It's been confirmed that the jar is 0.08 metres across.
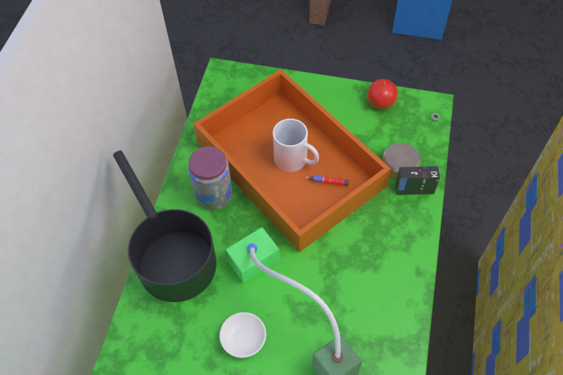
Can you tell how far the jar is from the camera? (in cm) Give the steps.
Real size = 8.0 cm, as given
Edges: (192, 182), (229, 173)
Size in the image = sqrt((229 - 192)^2 + (182 - 173)^2) = 38 px
Focal length ≈ 630 px
Depth = focal length * real size / size in the image = 630 * 8.0 / 38 = 132.6 cm
